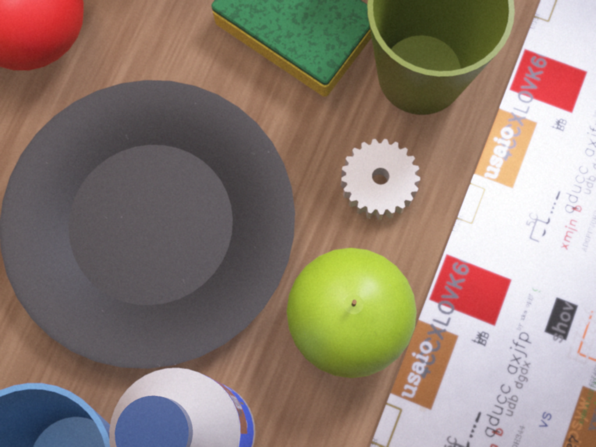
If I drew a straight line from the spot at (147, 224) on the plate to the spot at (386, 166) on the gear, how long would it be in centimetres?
Around 15.5 cm.
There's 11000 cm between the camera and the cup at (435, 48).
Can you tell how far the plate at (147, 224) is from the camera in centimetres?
Around 57 cm.
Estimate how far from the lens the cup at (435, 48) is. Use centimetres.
It looks closer to 59.3 cm, so I'd double-check that 11000 cm.
